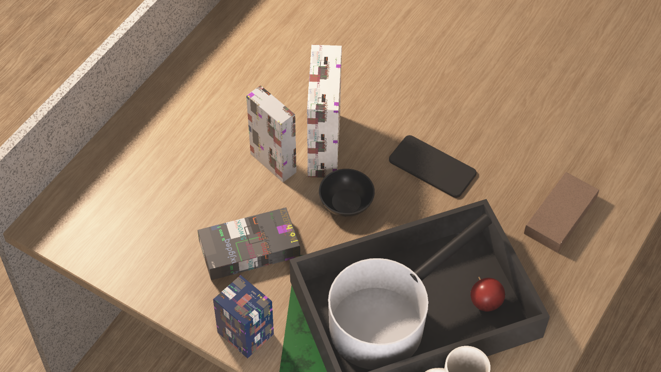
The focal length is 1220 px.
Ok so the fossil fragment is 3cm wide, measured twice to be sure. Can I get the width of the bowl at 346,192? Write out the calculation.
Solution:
Depth ~ 229.2 cm
Edge pixels: (319, 192), (374, 192)
Size in pixels = 374 - 319 = 55 px
True size = depth * size in pixels / focal length = 229.2 * 55 / 1220 = 10.3 cm
